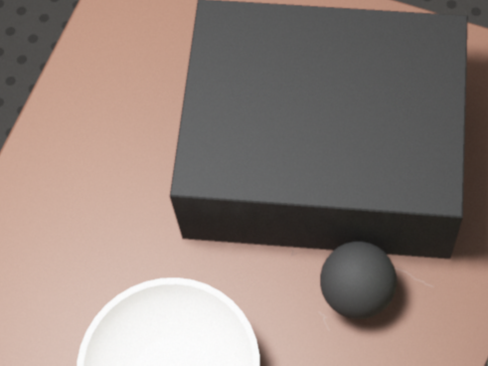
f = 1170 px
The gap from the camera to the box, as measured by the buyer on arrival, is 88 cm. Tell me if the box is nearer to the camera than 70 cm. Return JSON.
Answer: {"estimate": false}
